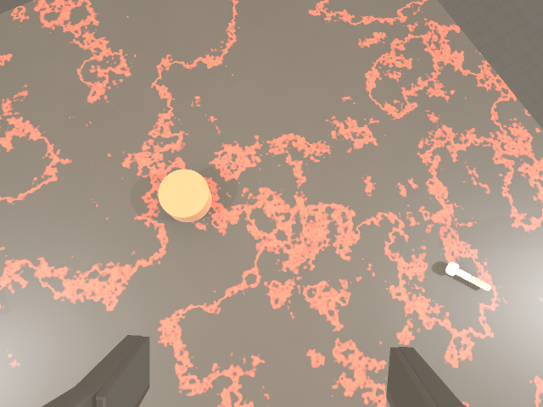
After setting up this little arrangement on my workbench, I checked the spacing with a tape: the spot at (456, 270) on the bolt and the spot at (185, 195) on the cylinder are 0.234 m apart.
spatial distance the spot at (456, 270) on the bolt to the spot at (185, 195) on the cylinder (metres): 0.234
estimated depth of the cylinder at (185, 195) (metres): 0.276
